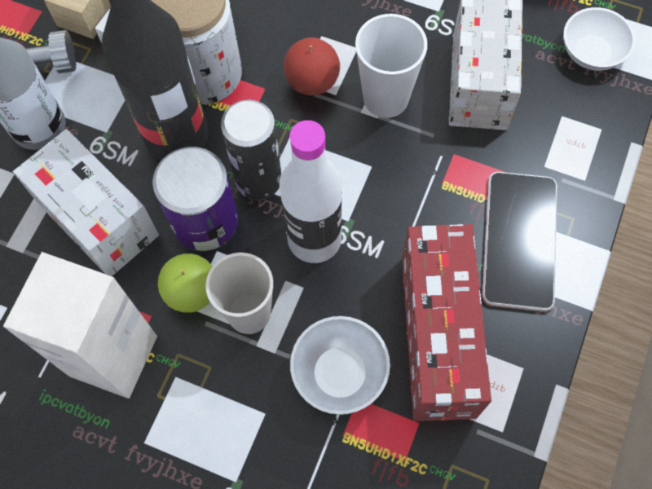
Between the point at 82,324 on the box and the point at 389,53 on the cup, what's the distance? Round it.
~0.47m
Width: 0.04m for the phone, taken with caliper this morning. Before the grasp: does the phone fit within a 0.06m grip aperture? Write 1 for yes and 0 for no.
1
